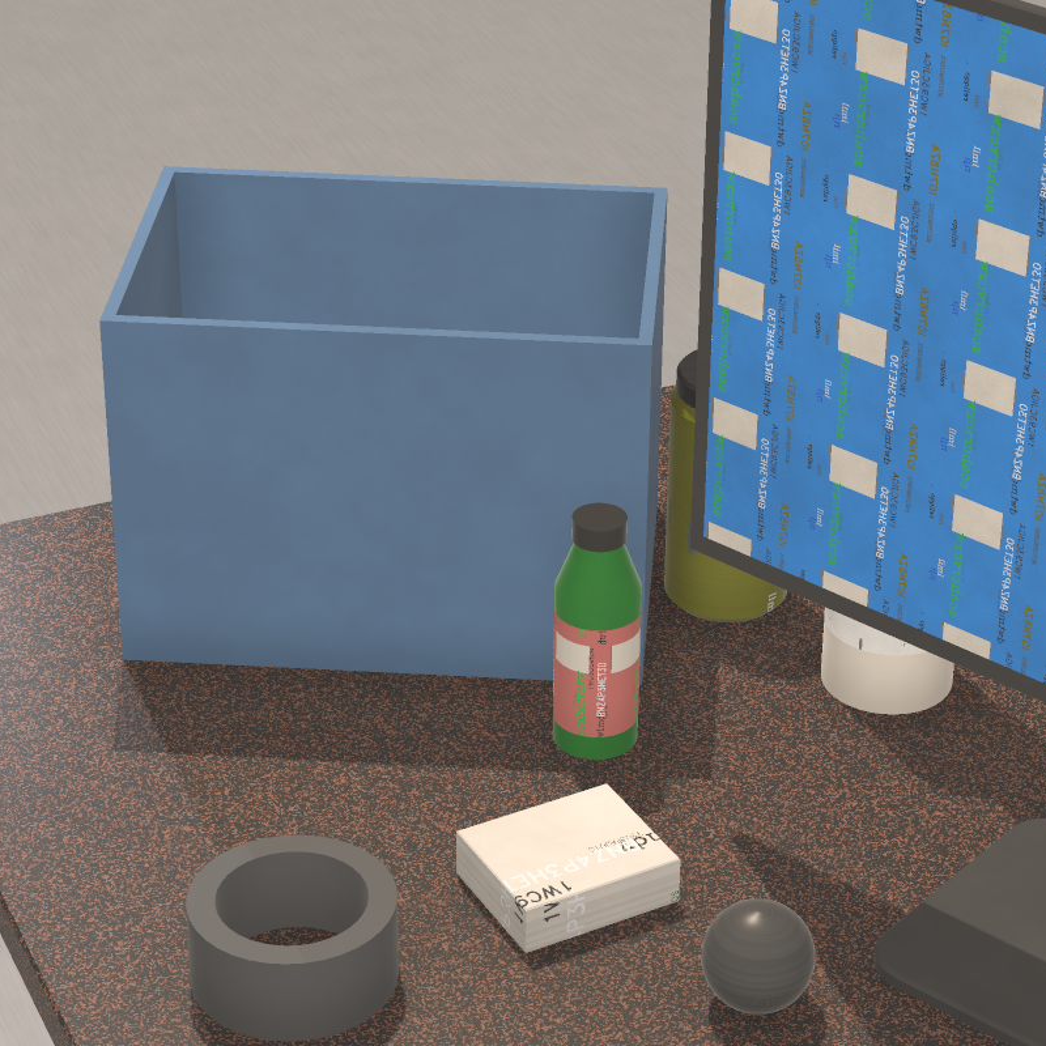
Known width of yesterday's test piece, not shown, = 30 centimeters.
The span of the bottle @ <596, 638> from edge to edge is 5 centimeters.
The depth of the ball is 158 centimeters.
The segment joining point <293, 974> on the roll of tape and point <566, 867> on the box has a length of 17 centimeters.
